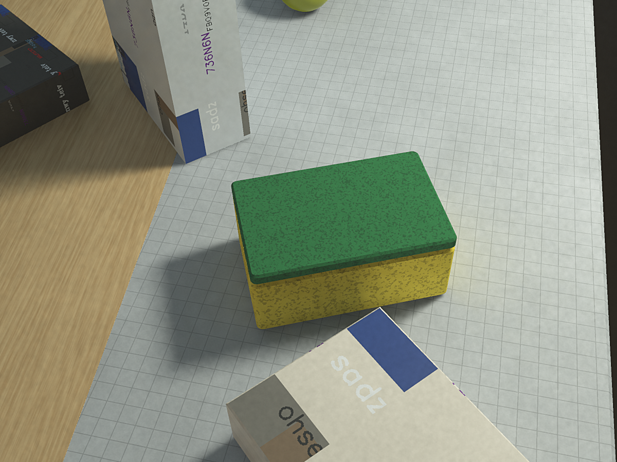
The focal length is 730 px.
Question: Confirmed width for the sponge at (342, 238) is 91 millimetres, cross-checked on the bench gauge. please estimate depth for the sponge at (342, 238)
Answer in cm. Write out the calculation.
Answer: True span ≈ 9.1 cm, as given
Edges: (242, 256), (446, 216)
Span in the image = √((446 - 242)² + (256 - 216)²) = 208 px
Distance from the camera = focal length · true span / span in the image = 730 · 9.1 / 208 = 31.9 cm
